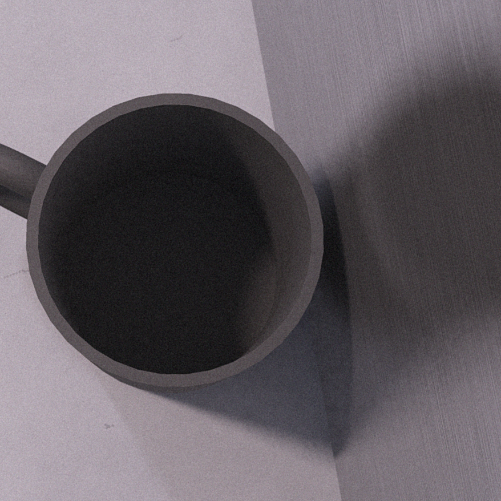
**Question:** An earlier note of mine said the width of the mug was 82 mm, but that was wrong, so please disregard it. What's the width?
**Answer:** ~72 mm.

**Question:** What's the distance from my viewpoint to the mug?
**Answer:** ~349 mm.

